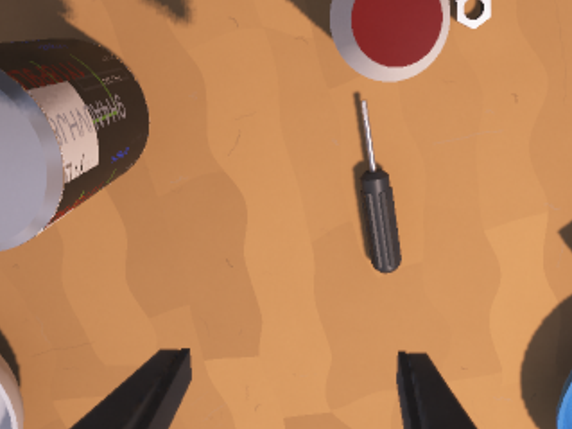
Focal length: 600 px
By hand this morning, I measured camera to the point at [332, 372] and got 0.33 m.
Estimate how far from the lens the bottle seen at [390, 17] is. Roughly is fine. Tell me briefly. 0.18 m from the camera.
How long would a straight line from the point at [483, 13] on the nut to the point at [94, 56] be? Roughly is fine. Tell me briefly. 0.17 m
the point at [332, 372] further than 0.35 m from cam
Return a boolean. False
